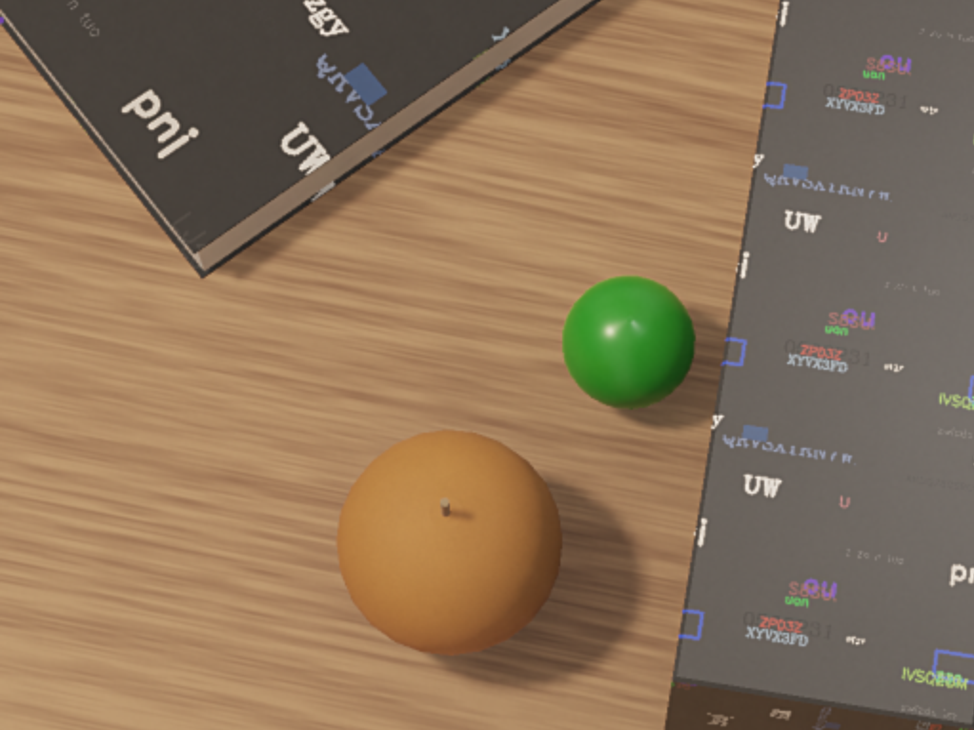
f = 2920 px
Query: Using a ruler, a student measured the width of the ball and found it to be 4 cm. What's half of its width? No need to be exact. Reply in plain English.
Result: Going by the figure you gave, it's 2 cm.
